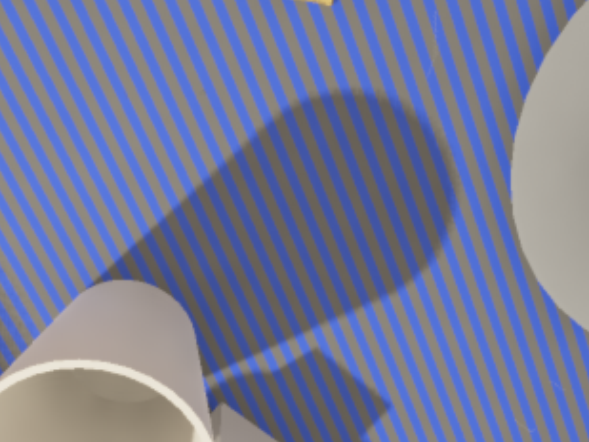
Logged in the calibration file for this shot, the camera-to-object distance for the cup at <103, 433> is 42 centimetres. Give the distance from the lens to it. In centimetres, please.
42 cm

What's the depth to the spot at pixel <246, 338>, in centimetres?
about 44.4 cm

